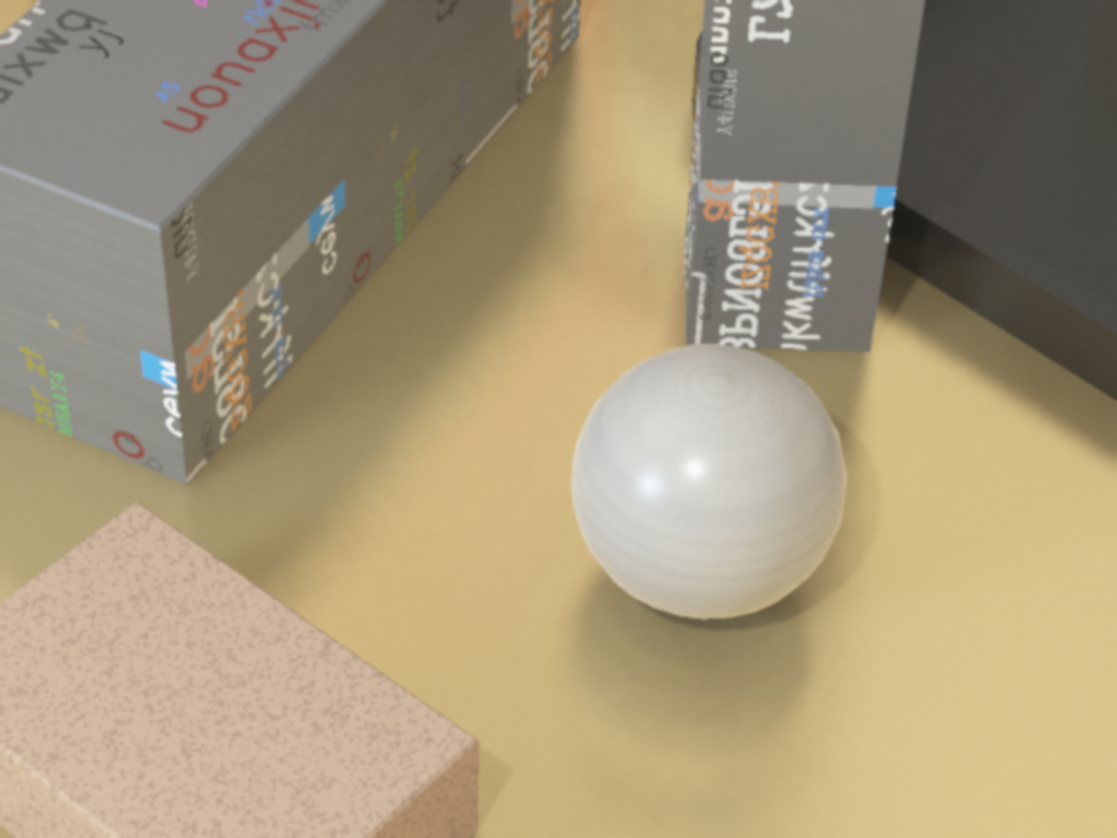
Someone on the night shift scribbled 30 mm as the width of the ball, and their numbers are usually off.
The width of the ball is 55 mm.
